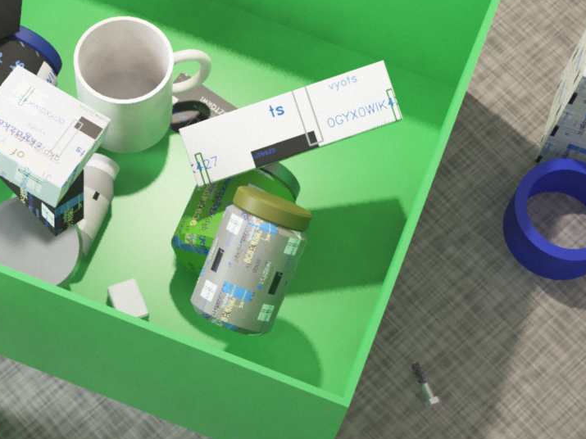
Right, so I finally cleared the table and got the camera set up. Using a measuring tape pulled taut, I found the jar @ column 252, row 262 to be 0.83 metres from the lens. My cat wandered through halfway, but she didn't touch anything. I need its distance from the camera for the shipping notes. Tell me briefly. 0.83 metres.
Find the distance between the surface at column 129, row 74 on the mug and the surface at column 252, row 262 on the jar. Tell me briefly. 0.22 metres
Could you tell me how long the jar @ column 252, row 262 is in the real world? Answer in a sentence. It's 0.082 metres long.
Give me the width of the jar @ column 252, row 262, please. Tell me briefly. 0.05 metres
